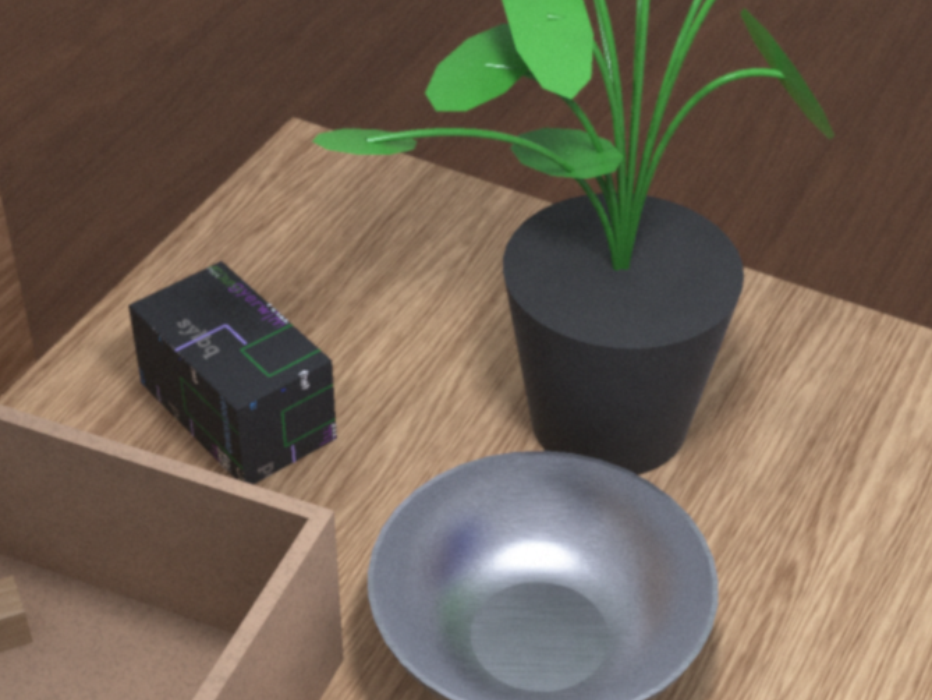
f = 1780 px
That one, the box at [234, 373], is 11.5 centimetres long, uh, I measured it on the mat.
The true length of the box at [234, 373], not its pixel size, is 11.5 centimetres.
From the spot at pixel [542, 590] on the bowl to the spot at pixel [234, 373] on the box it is 18.5 centimetres.
